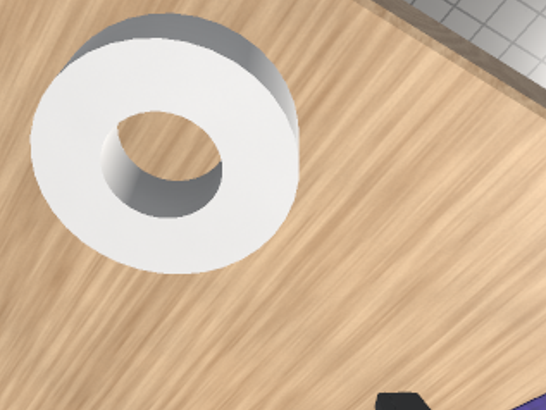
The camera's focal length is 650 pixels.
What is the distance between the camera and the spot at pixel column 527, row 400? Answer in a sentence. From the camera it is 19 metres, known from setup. 19 metres can't be right. It looks like about 0.233 metres.
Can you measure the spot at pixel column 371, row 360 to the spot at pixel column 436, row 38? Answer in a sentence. That's roughly 0.109 metres.
